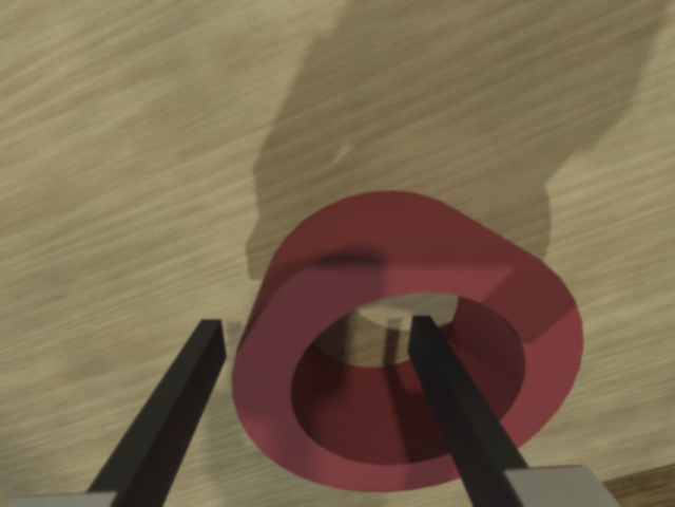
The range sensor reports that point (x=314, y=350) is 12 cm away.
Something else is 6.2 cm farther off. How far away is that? That comes to 18.2 cm.
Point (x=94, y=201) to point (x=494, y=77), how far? It comes to 13.4 cm.
